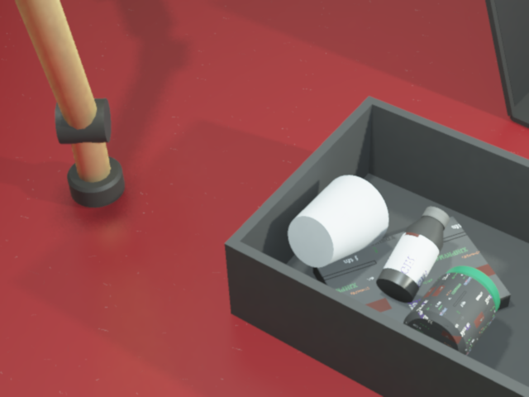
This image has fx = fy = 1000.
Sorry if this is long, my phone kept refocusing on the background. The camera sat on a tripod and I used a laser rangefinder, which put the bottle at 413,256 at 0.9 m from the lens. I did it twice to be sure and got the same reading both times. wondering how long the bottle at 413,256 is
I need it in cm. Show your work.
Distance = 90.0 cm, as given
Edges: (390, 297), (440, 210)
Size in the image = sqrt((440 - 390)^2 + (297 - 210)^2) = 100 px
Real size = distance * size in the image / focal length = 90.0 * 100 / 1000 = 9.0 cm
